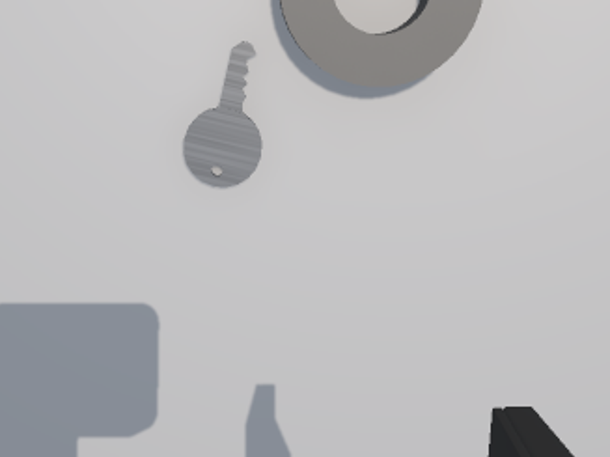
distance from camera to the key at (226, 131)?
0.357 m.
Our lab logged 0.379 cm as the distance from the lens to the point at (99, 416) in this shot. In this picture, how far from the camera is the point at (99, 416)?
That 0.379 cm doesn't fit this picture. I'd estimate 0.379 m.
